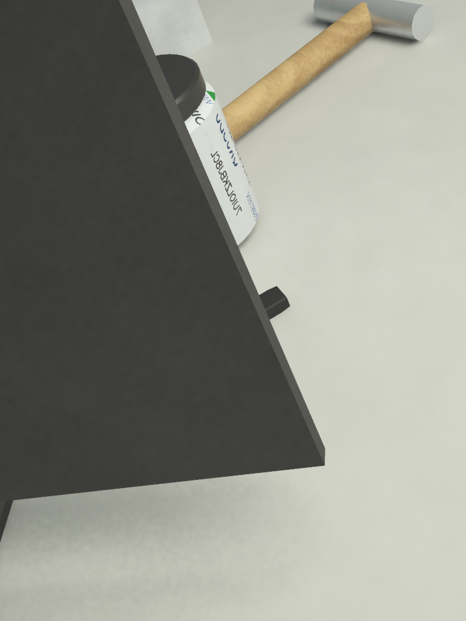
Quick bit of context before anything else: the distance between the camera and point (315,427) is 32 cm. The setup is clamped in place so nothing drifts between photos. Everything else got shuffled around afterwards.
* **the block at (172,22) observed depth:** 75.7 cm
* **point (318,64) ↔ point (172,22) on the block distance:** 16.9 cm
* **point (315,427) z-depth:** 32 cm
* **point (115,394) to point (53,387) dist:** 2.3 cm
